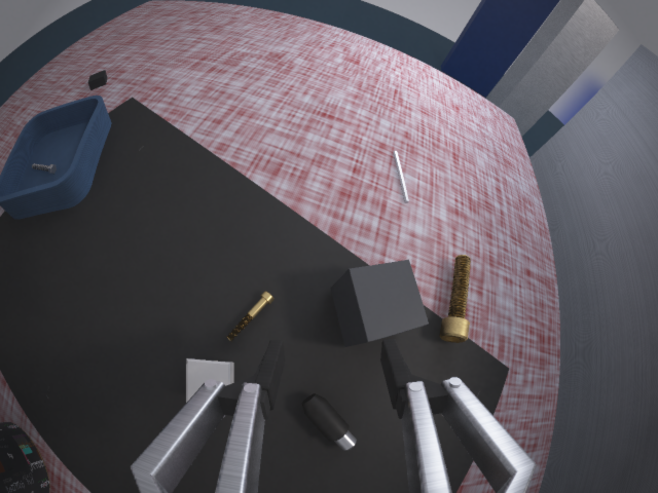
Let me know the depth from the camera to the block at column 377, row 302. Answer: 16 cm
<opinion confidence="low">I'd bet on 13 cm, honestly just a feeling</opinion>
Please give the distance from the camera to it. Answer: 16 cm
